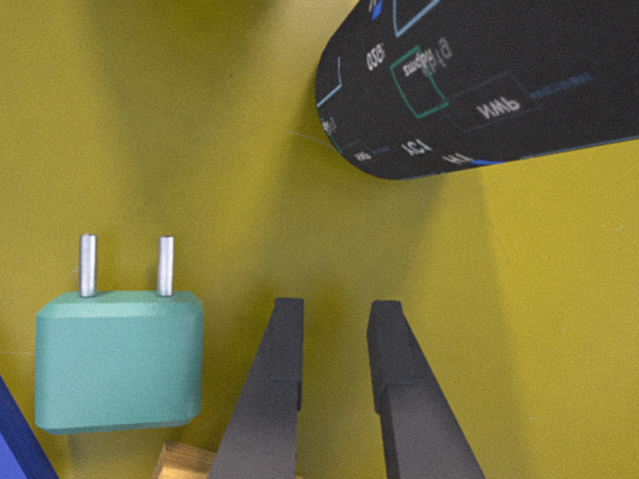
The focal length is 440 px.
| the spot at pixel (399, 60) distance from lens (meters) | 0.083 |
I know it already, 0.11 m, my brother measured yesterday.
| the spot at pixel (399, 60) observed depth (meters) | 0.11 |
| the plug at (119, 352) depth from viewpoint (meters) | 0.134 |
